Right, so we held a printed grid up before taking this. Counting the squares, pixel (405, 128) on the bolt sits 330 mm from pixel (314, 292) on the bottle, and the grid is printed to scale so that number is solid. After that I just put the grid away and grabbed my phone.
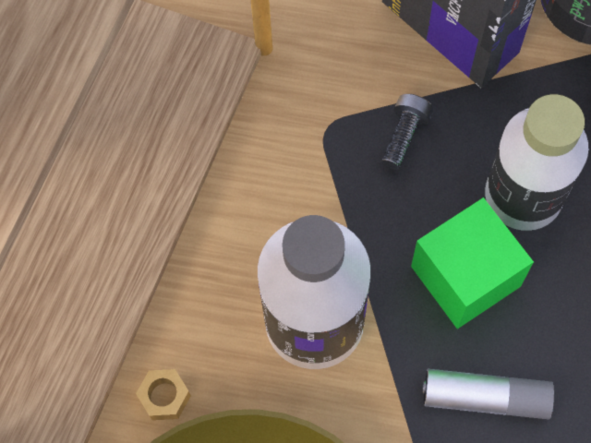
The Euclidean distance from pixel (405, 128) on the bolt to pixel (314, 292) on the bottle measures 330 mm.
